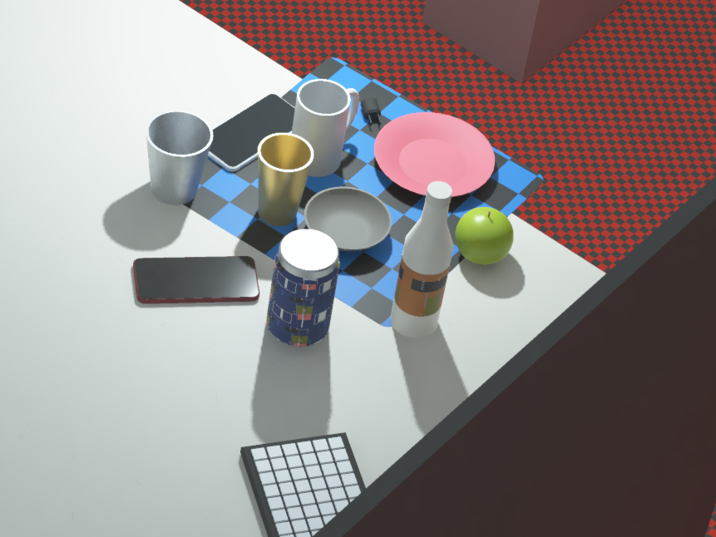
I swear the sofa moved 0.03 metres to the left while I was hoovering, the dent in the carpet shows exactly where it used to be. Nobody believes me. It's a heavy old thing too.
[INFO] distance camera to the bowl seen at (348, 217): 3.59 metres
